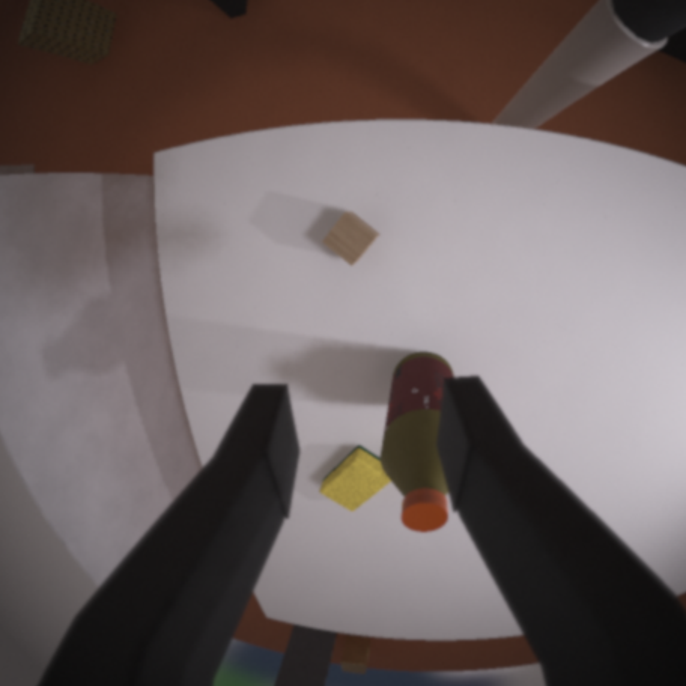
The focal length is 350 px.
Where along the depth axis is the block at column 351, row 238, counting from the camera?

~30 centimetres.

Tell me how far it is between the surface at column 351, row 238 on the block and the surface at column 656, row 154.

~149.9 centimetres.

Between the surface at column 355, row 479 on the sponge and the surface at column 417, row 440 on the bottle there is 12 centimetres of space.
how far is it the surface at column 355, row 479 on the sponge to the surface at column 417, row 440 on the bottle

12 centimetres.

